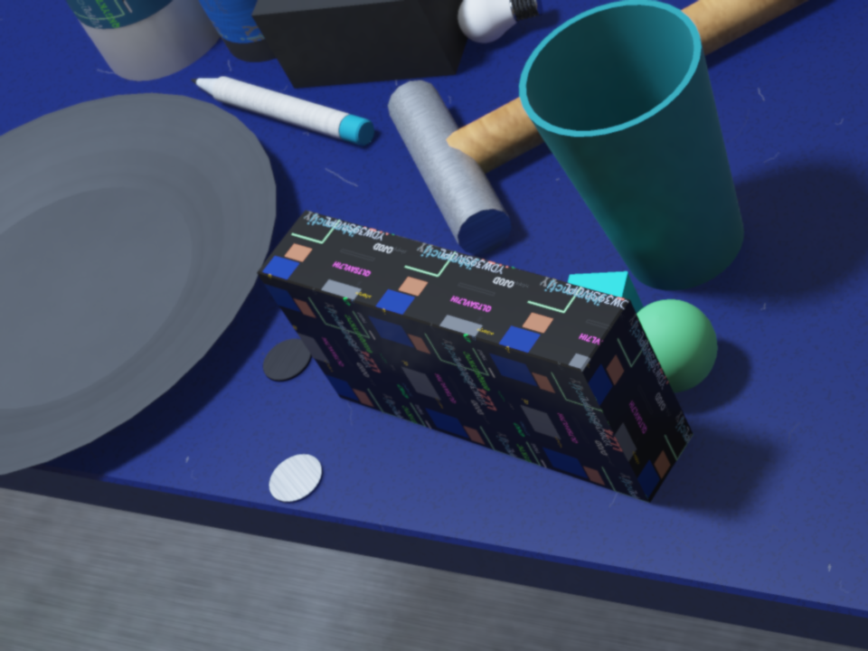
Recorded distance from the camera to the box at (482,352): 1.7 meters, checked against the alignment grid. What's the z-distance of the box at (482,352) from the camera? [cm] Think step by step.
Depth ≈ 170.0 cm (your figure)
No estimate is needed, so the answer is 170.0 cm.
